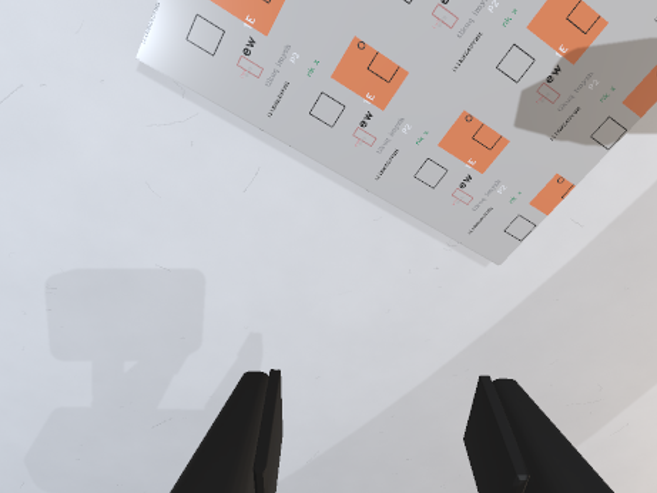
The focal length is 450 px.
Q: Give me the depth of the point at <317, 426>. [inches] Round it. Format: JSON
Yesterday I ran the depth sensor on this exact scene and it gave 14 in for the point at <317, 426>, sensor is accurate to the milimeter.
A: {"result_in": 14}
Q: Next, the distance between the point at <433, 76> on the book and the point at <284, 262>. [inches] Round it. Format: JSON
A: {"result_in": 5}
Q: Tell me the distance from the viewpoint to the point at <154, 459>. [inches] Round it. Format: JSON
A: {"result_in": 15}
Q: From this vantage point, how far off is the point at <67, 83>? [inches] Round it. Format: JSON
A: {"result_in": 9}
